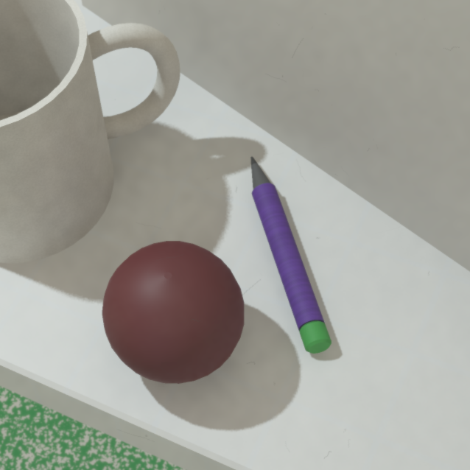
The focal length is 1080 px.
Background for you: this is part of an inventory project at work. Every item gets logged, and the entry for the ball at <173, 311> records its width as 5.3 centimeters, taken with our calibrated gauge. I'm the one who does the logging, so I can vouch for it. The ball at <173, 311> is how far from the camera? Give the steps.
True span ≈ 5.3 cm (given)
Opposite edges: (102, 312), (244, 312)
Span in pixels = 244 − 102 = 142 px
Distance = focal length × true span ÷ span in pixels = 1080 × 5.3 ÷ 142 = 40.3 cm
